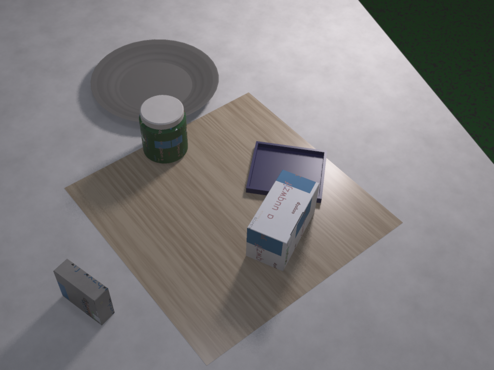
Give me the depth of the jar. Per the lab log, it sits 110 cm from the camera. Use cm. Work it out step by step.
Depth = 110.0 cm (as stated)
So the depth is 110.0 cm.
